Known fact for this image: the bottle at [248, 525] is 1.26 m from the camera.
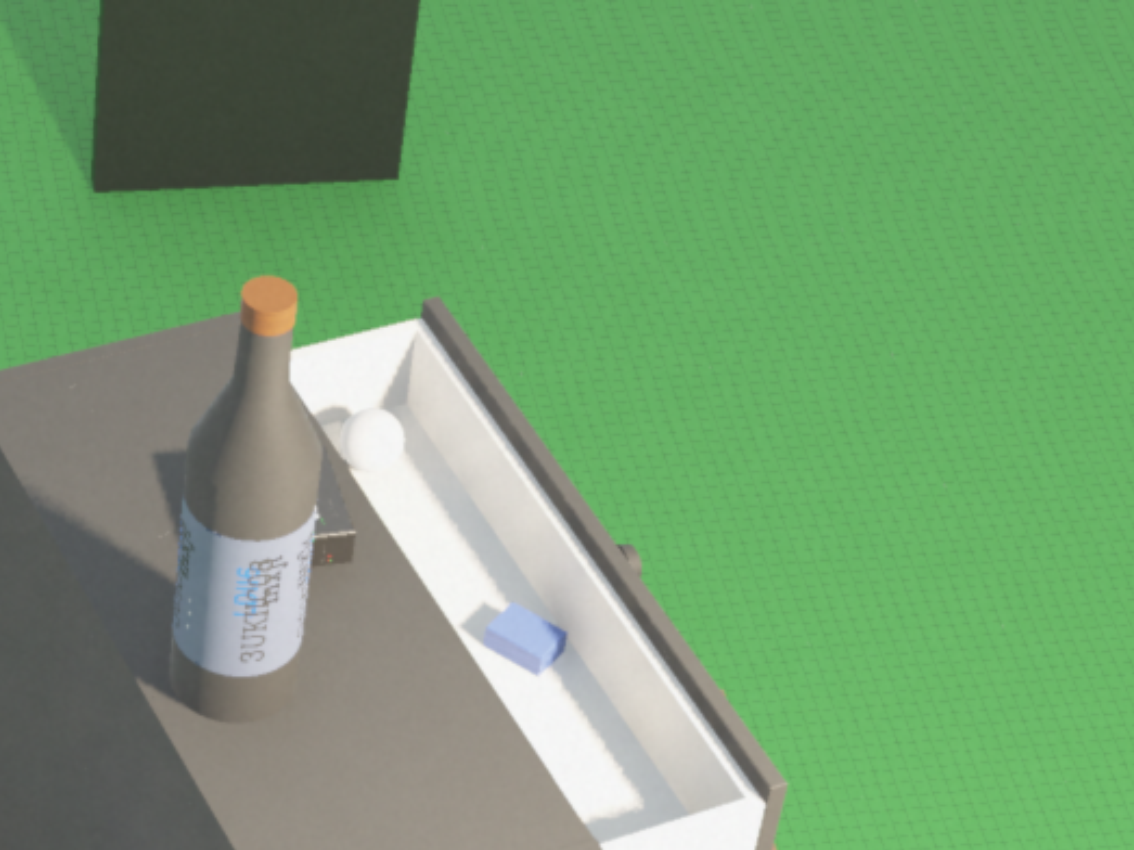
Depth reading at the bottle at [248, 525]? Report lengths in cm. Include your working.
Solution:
Depth = 126.0 cm (your figure)
So the depth is 126.0 cm.
